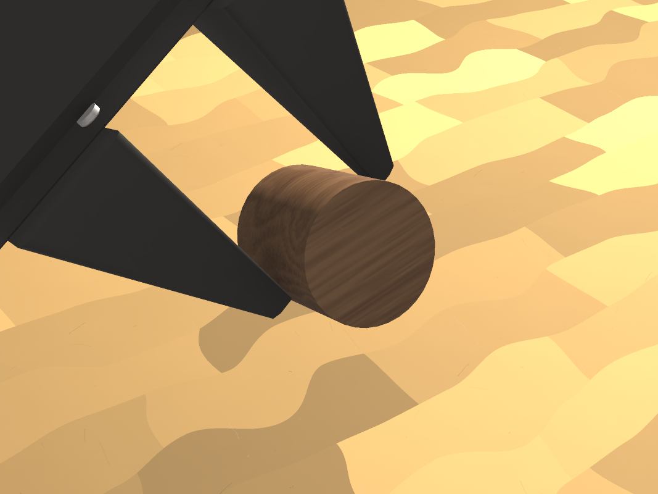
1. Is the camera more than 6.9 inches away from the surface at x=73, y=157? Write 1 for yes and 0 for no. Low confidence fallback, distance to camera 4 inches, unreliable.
1
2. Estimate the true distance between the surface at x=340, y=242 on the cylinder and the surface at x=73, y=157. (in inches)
2.2
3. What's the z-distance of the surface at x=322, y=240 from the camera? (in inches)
9.1
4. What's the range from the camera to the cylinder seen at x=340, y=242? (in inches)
9.2
